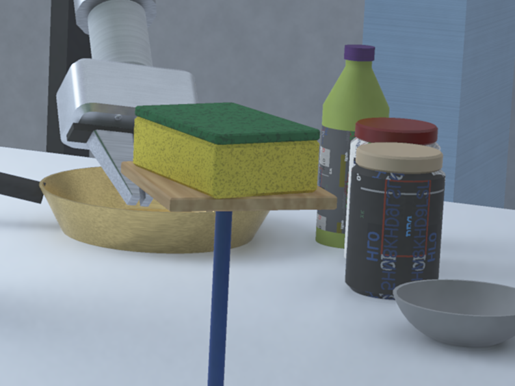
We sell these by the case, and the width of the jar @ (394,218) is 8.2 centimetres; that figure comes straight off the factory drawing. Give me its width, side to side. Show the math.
True span ≈ 8.2 cm (as stated)
Answer: 8.2 cm
